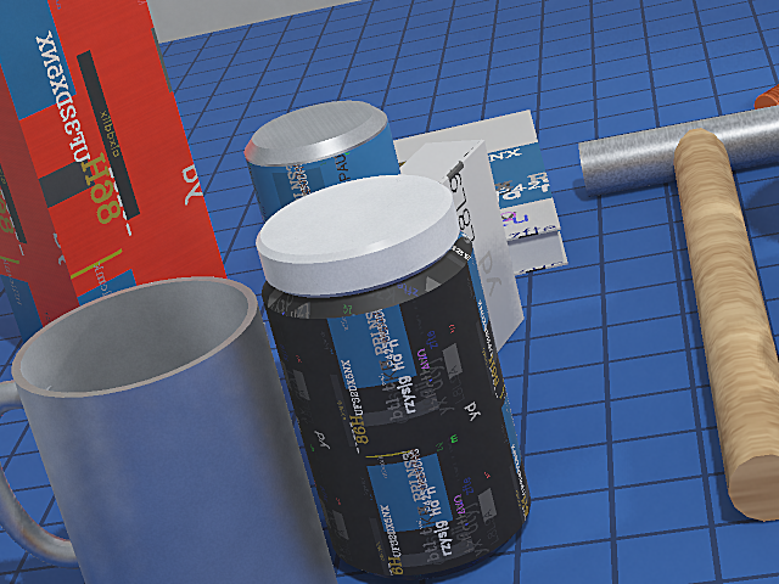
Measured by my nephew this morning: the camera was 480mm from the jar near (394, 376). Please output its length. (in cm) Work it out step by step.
Distance ≈ 48.0 cm (from the question)
Endpoints: (345, 183), (443, 574)
Apparent span = √((443 - 345)² + (574 - 183)²) = 403 px
Focal length ≈ 1770 px
Physical span = distance · apparent span / focal length = 48.0 · 403 / 1770 = 10.9 cm
